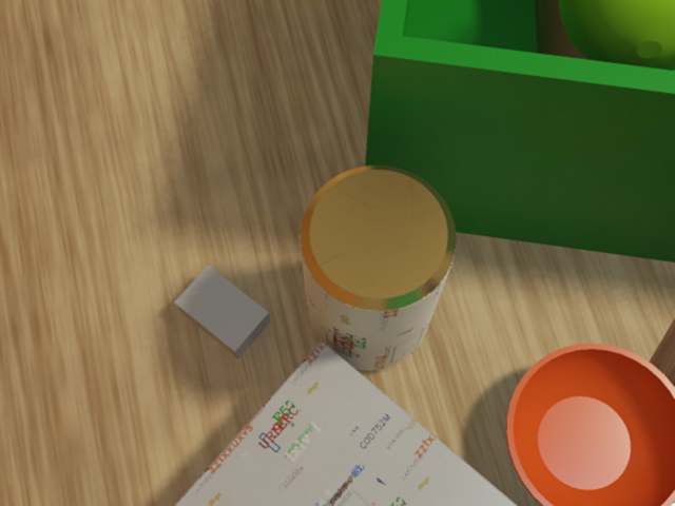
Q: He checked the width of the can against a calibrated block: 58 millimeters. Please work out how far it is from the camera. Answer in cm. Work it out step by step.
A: True span = 5.8 cm (as stated)
Opposite edges: (301, 239), (440, 292)
Apparent span = √((440 − 301)² + (292 − 239)²) = 149 px
Focal length ≈ 890 px
Depth = focal length × true span / apparent span = 890 × 5.8 / 149 = 34.6 cm
